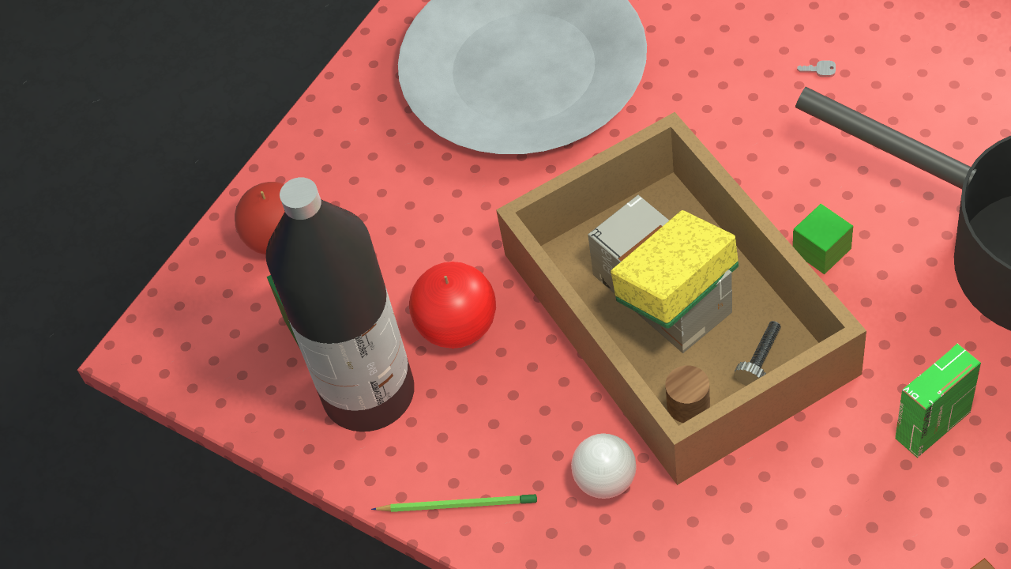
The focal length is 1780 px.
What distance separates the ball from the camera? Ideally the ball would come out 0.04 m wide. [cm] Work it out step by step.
Physical span ≈ 5.5 cm
Opposite edges: (580, 488), (626, 443)
Span in pixels = √((626 - 580)² + (488 - 443)²) = 64 px
Distance = focal length × physical span / span in pixels = 1780 × 5.5 / 64 = 153.0 cm
